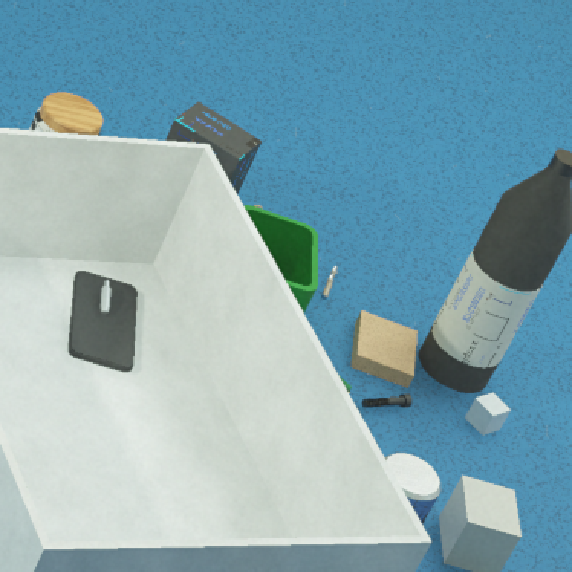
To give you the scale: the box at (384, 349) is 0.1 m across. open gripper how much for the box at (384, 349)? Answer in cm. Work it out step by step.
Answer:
True size = 10.0 cm (your figure)
So the width is 10.0 cm.
